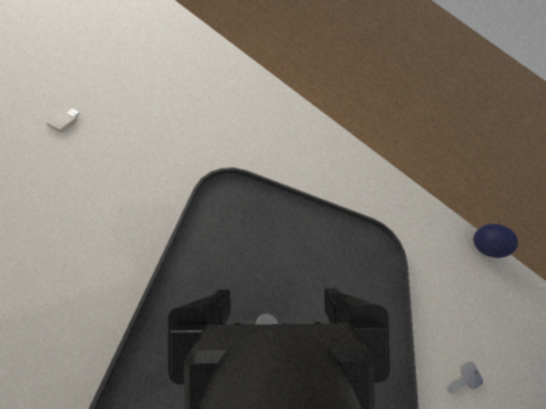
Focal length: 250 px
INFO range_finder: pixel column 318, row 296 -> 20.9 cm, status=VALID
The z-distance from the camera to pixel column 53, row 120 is 20.6 cm.
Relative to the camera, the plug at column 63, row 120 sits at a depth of 20.9 cm.
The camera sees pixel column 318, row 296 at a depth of 20.9 cm.
